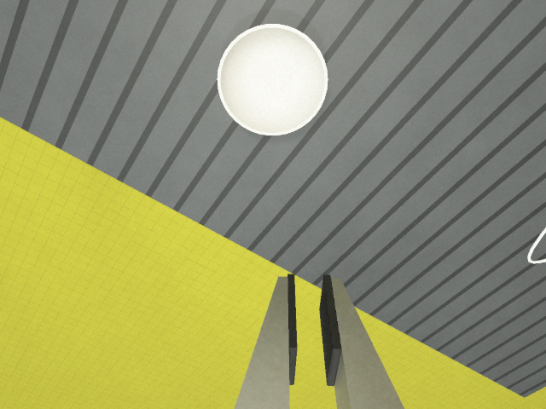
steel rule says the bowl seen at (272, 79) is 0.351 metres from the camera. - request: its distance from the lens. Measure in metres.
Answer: 0.351 metres
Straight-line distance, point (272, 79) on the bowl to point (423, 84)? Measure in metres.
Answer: 0.14 metres
